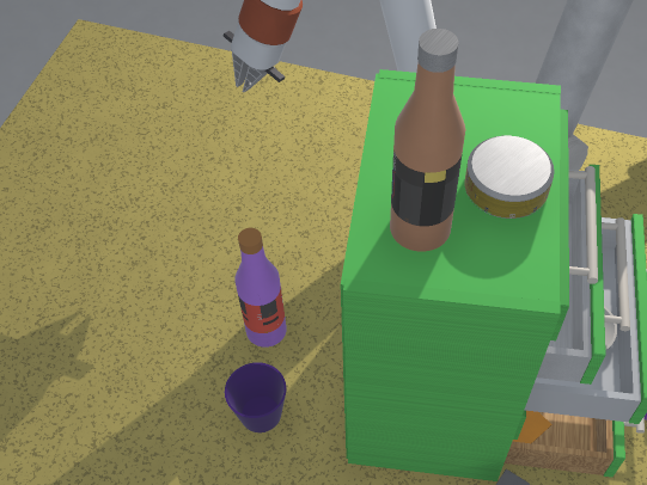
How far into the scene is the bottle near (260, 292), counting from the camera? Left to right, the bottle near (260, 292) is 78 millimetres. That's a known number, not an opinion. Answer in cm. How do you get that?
Actual span = 7.8 cm (given)
Edges: (237, 291), (279, 283)
Span in the image = √((279 − 237)² + (291 − 283)²) = 43 px
Focal length ≈ 860 px
Distance = focal length × actual span ÷ span in the image = 860 × 7.8 ÷ 43 = 156.0 cm
